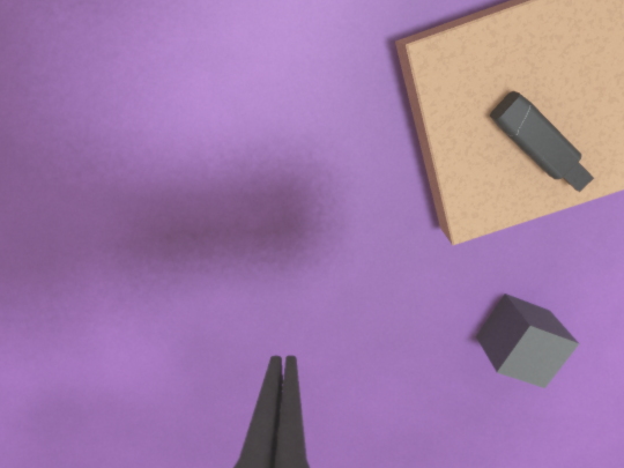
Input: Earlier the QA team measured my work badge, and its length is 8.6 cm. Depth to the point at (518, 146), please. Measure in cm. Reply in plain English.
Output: In camera coordinates, the point at (518, 146) has a depth of 20.1 cm.
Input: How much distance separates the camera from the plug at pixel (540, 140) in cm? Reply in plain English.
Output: Relative to the camera, the plug at pixel (540, 140) sits at a depth of 19.4 cm.
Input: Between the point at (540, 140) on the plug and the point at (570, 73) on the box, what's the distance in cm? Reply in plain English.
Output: Measured point to point, the point at (540, 140) on the plug and the point at (570, 73) on the box are 2.9 cm apart.
